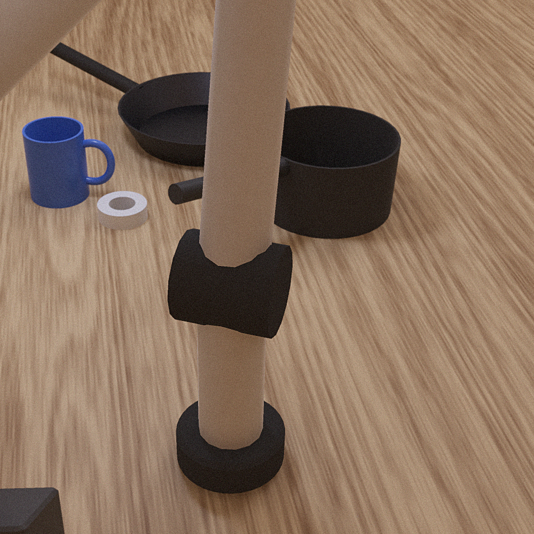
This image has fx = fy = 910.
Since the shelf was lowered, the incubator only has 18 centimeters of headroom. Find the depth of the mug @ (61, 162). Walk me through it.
Physical size ≈ 10.4 cm
Endpoints: (26, 166), (112, 154)
Apparent size = √((112 - 26)² + (166 - 154)²) = 87 px
Distance from the camera = focal length × physical size / apparent size = 910 × 10.4 / 87 = 108.8 cm
